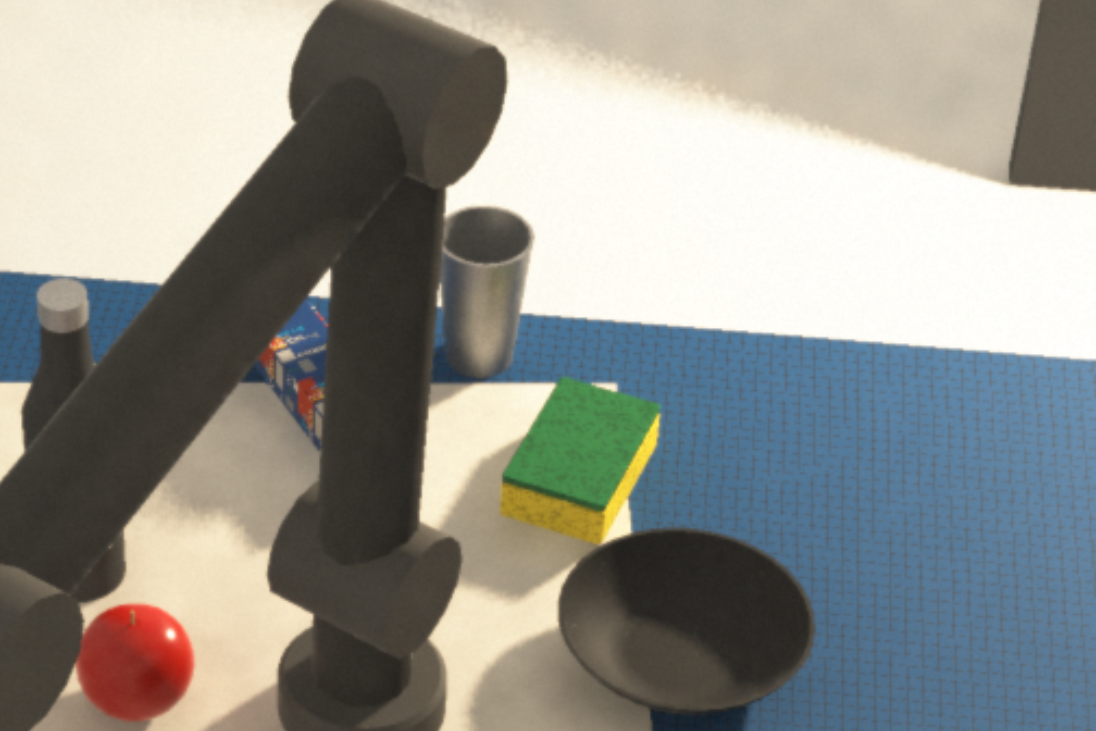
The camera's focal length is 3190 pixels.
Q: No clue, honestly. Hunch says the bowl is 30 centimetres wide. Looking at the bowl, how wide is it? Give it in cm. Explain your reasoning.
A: Depth ≈ 197.6 cm
Endpoints: (557, 611), (815, 631)
Size in the image = √((815 − 557)² + (631 − 611)²) = 259 px
True size = depth × size in the image / focal length = 197.6 × 259 / 3190 = 16.0 cm
